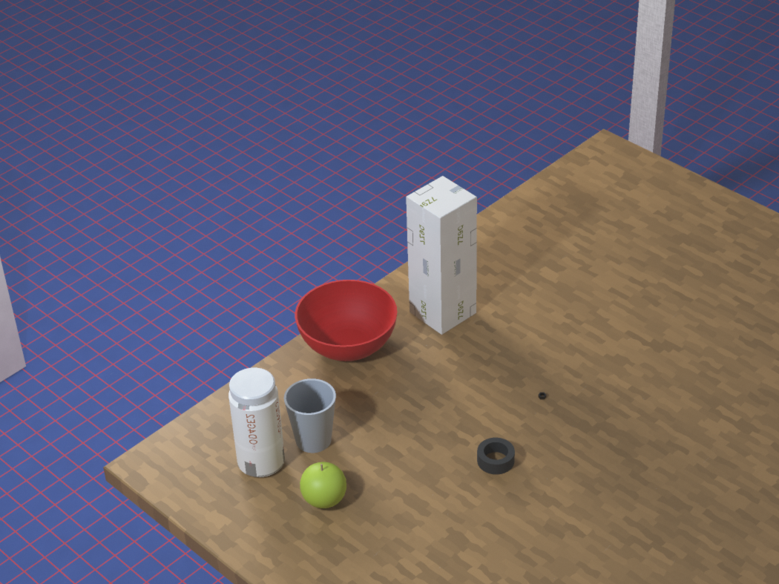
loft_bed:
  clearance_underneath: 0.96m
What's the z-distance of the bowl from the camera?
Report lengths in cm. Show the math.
True size ≈ 14.2 cm
Edge pixels: (296, 320), (395, 320)
Size in the image = 395 - 296 = 99 px
Focal length ≈ 1630 px
Distance from the camera = focal length * true size / size in the image = 1630 * 14.2 / 99 = 233.8 cm
